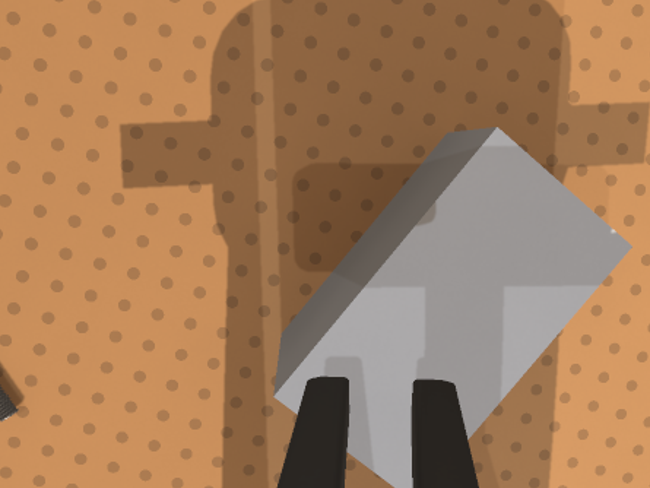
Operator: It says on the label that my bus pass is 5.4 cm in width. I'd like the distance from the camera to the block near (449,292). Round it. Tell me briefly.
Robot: The distance between the lens and the block near (449,292) is 13 cm.
